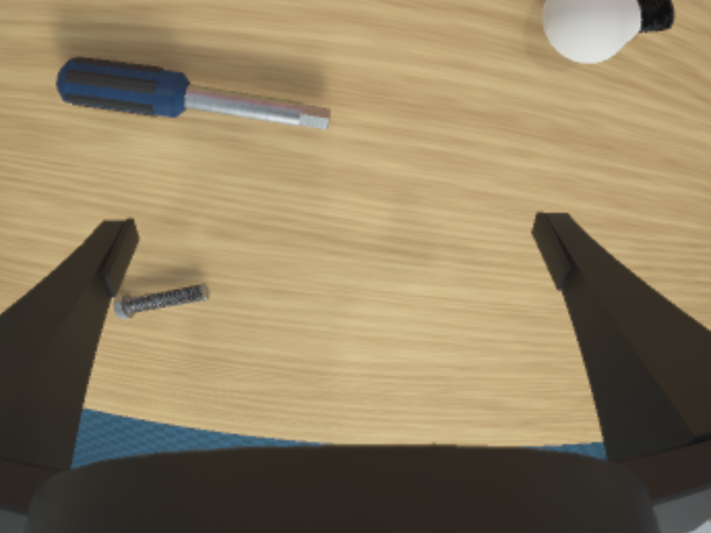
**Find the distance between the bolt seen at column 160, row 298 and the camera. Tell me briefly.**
It's about 232 millimetres away.

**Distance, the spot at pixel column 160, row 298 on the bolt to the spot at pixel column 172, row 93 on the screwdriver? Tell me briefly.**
That's roughly 110 millimetres.

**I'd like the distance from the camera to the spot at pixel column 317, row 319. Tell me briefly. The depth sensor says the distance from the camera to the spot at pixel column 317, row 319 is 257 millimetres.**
It's 257 millimetres, as stated.

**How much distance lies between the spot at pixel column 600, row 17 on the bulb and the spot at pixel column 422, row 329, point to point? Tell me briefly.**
It comes to 175 millimetres.

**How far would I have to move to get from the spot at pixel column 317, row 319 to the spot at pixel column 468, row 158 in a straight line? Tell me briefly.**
110 millimetres

